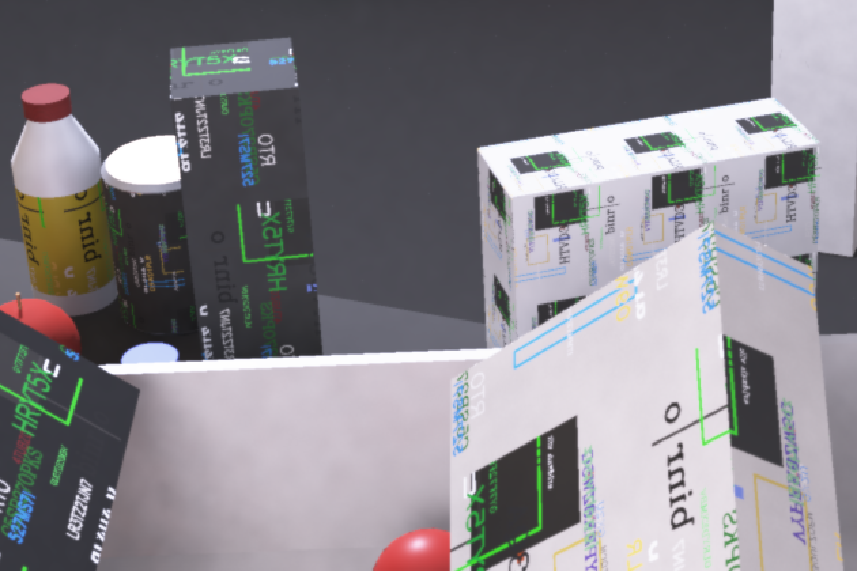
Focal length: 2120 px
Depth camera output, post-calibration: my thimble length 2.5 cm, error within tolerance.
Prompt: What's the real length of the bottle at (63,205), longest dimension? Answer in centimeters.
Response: 15.3 cm

